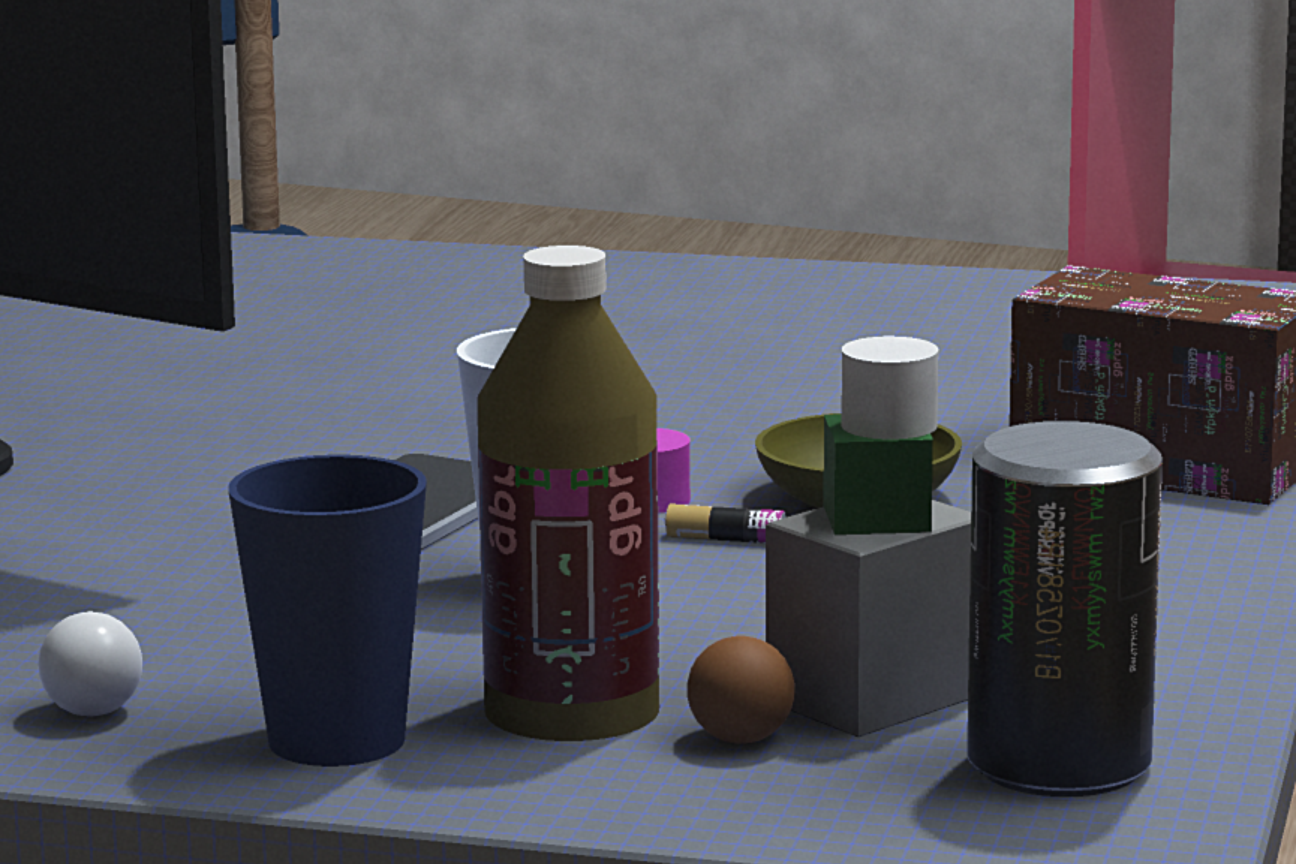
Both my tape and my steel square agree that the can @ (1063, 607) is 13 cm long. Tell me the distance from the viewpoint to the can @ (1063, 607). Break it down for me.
Actual span ≈ 13.0 cm (from the question)
Opposite edges: (1056, 796), (1068, 422)
Span in pixels = sqrt((1068 - 1056)^2 + (796 - 422)^2) = 374 px
Focal length ≈ 3800 px
Distance = focal length * actual span / span in pixels = 3800 * 13.0 / 374 = 132.1 cm
